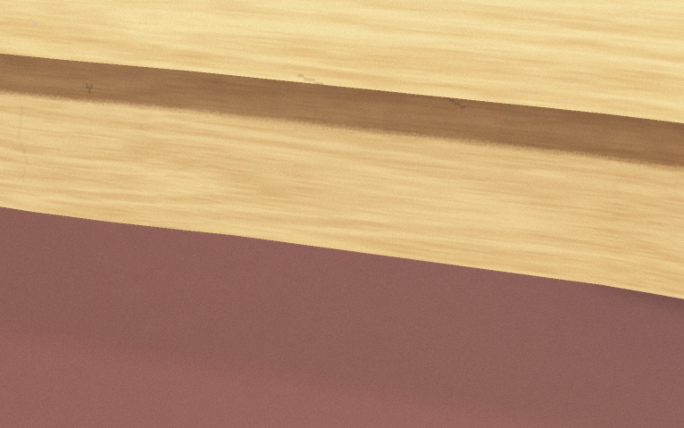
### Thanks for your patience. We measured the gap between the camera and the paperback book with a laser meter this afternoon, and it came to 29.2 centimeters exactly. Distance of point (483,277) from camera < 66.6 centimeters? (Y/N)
Y

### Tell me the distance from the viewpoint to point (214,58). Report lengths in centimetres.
roughly 21.9 centimeters

